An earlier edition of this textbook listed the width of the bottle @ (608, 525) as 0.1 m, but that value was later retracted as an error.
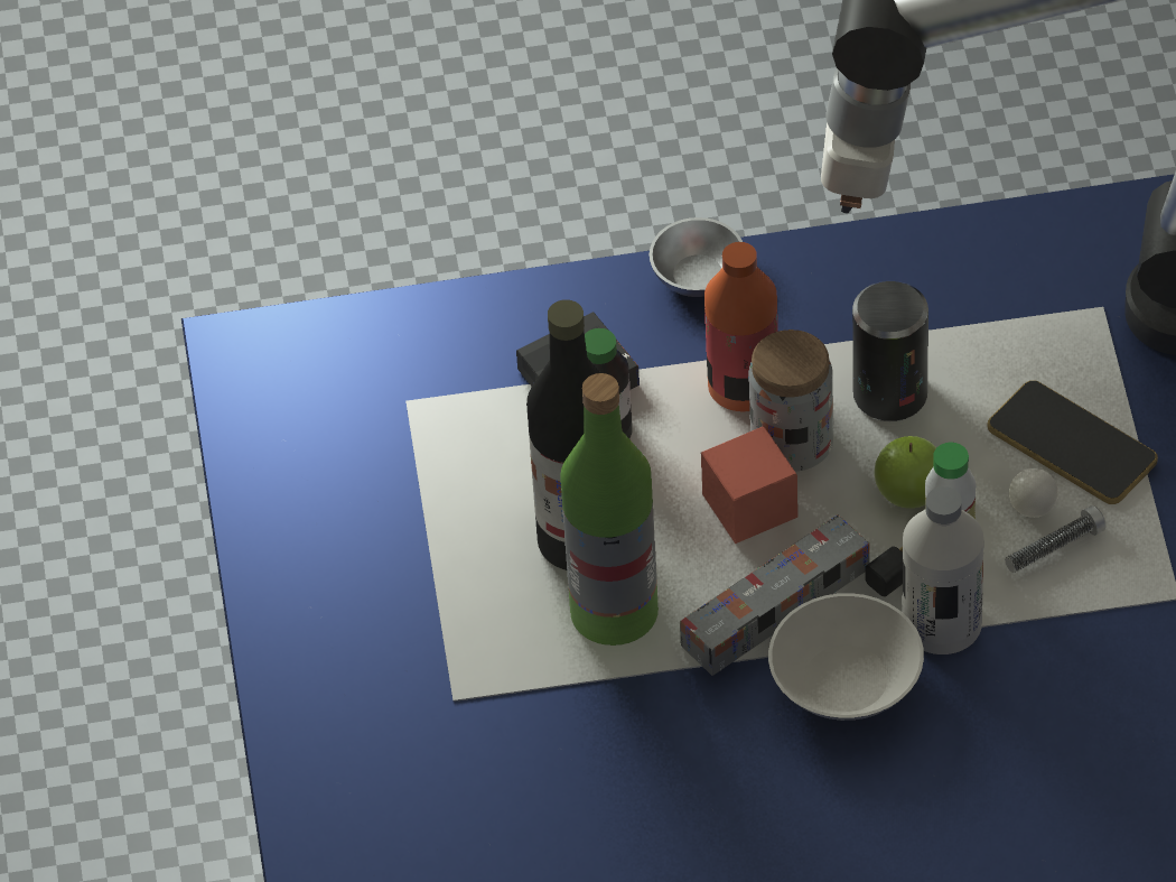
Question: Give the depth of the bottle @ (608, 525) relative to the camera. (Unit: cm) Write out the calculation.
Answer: Real span ≈ 7.4 cm
Edge pixels: (564, 512), (652, 506)
Span in the image = √((652 − 564)² + (512 − 506)²) = 88 px
Focal length ≈ 5600 px
Distance from the camera = focal length × real span ÷ span in the image = 5600 × 7.4 ÷ 88 = 470.9 cm
